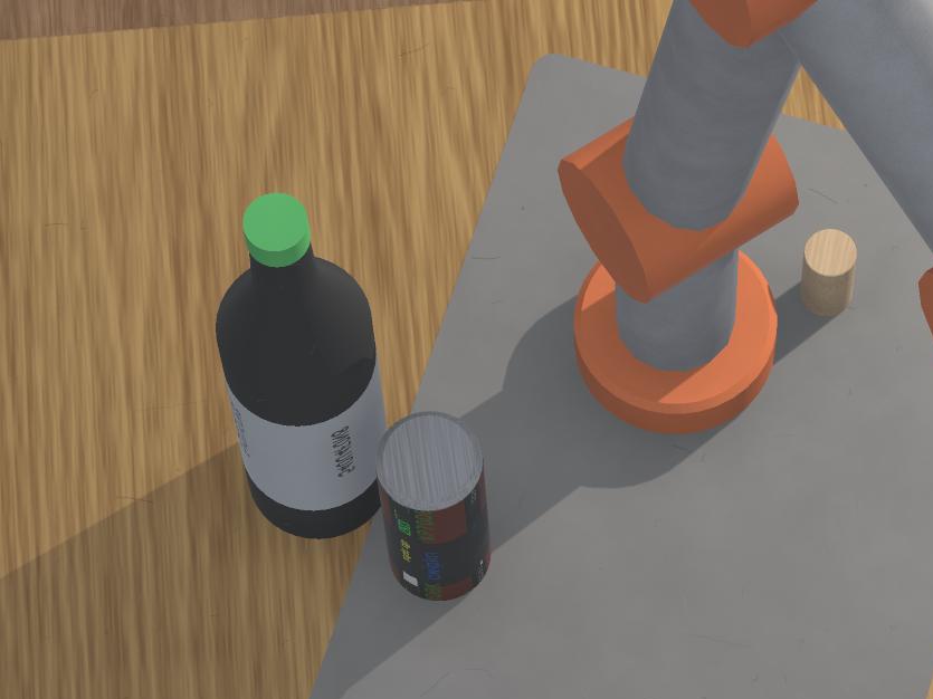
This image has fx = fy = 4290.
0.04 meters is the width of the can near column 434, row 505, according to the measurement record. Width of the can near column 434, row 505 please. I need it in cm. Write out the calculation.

Physical size = 4.0 cm (from the question)
No estimate is needed, so the answer is 4.0 cm.
